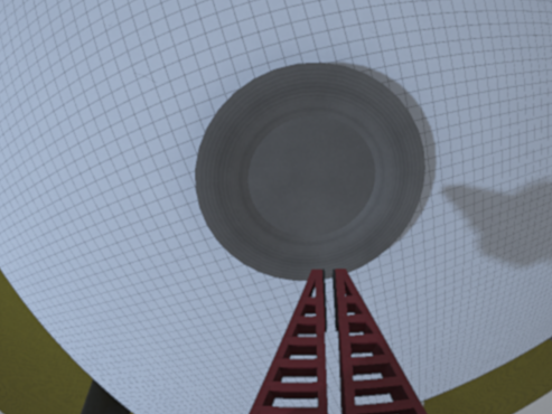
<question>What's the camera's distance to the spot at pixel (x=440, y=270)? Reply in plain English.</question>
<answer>27.1 cm.</answer>
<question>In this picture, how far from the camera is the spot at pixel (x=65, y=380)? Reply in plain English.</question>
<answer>Approximately 176.3 cm.</answer>
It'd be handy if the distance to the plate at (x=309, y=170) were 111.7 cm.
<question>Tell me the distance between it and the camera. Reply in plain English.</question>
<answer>Depth: 22 cm.</answer>
